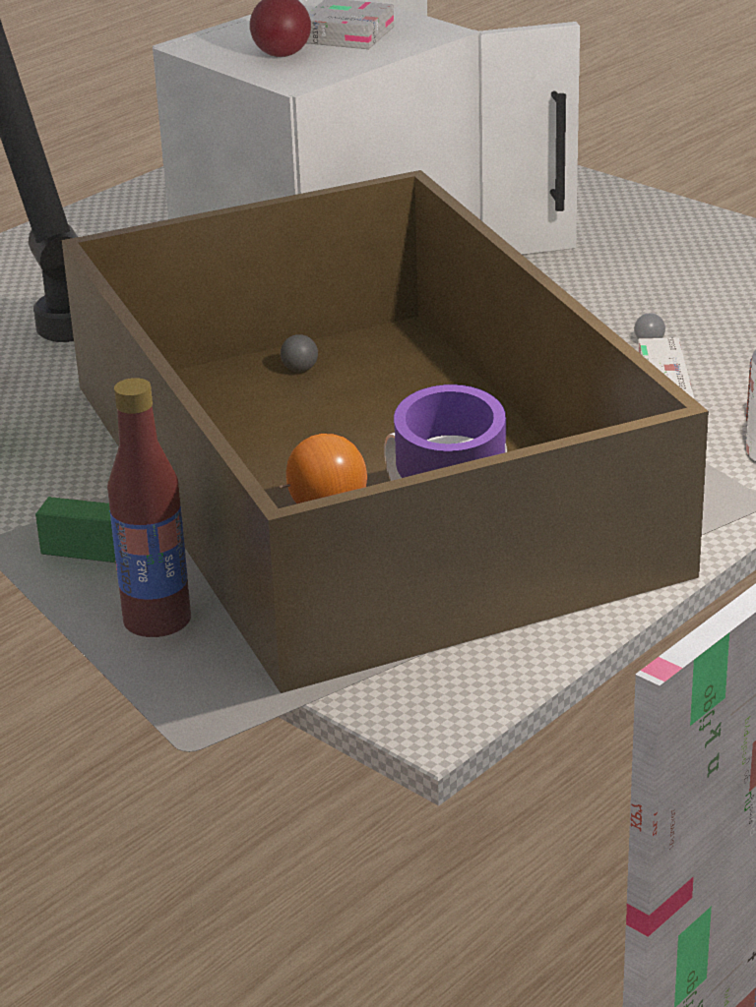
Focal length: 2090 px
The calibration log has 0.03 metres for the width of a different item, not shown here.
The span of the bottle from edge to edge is 0.06 metres.
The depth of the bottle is 1.76 metres.
